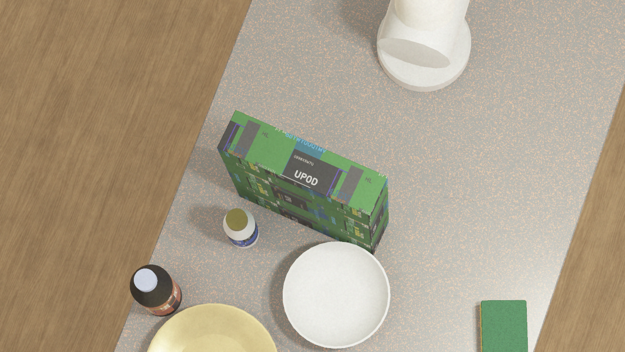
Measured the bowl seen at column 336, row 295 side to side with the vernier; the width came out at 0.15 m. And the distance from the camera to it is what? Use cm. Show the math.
True size = 15.0 cm (your figure)
Opposite edges: (289, 271), (384, 318)
Size in the image = √((384 − 289)² + (318 − 271)²) = 106 px
Focal length ≈ 1550 px
Depth = focal length × true size ÷ size in the image = 1550 × 15.0 ÷ 106 = 219.3 cm
